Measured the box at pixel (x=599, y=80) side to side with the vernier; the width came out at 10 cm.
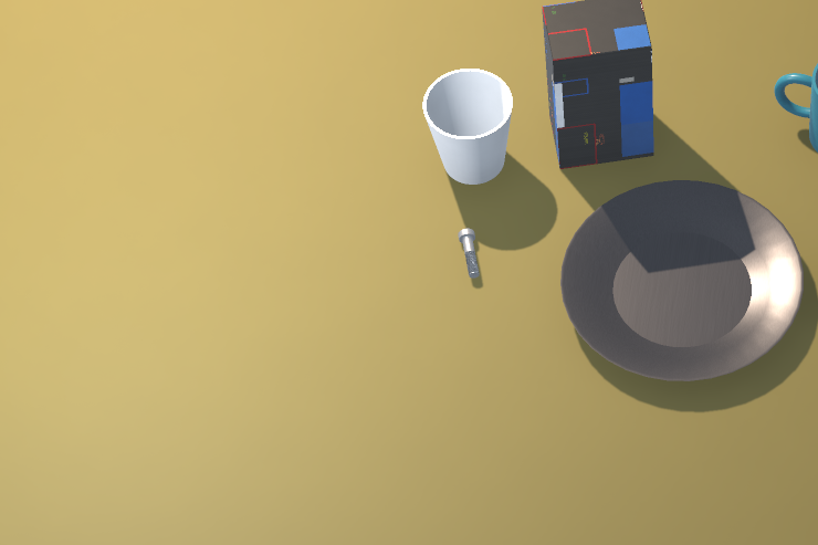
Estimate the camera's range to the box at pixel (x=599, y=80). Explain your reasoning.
True size = 10.0 cm (as stated)
Edge pixels: (548, 88), (652, 73)
Size in pixels = √((652 - 548)² + (88 - 73)²) = 105 px
Focal length ≈ 2750 px
Distance = focal length × true size / size in pixels = 2750 × 10.0 / 105 = 261.9 cm
